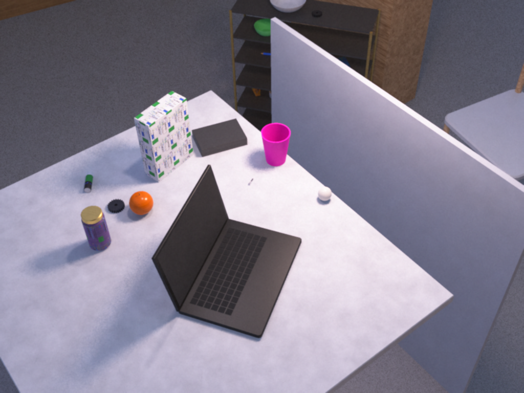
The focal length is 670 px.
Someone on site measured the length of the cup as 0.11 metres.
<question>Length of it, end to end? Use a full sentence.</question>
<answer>The longest visible dimension of the cup is 0.11 metres.</answer>
